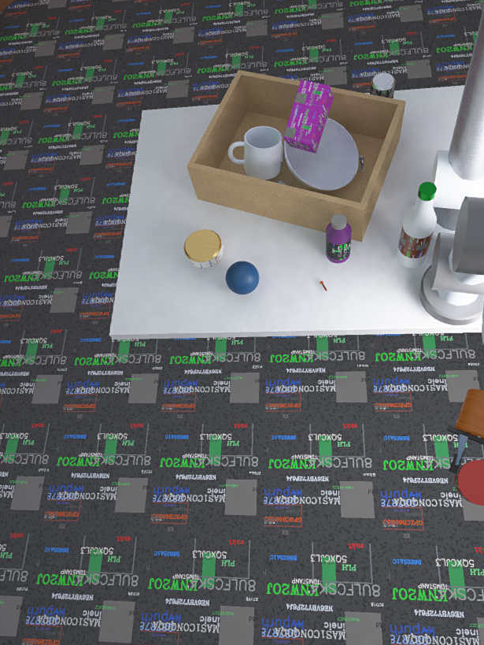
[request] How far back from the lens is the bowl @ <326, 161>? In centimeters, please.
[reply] 132.2 cm
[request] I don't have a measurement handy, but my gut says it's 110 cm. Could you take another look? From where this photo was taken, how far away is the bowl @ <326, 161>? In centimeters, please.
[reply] 132.2 cm
